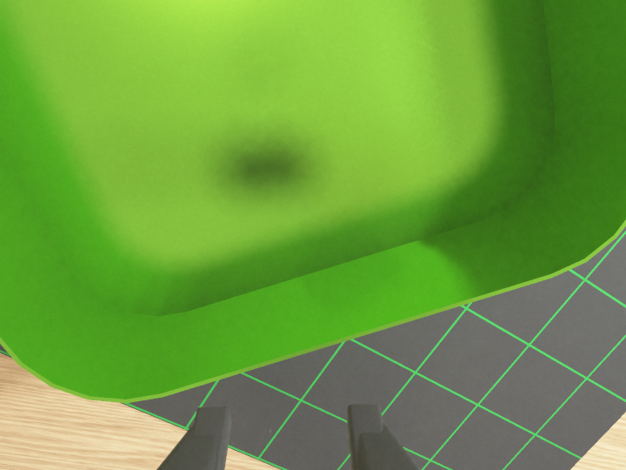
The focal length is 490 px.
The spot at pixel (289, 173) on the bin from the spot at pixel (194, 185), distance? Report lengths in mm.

Somewhere around 54 millimetres.

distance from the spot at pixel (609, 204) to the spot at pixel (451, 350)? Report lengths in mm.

Approximately 144 millimetres.

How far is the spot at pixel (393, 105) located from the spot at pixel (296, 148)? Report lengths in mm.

Looks like 58 millimetres.

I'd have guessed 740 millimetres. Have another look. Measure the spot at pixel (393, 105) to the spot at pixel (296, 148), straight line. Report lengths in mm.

Roughly 58 millimetres.

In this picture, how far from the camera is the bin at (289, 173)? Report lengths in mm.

Around 277 millimetres.

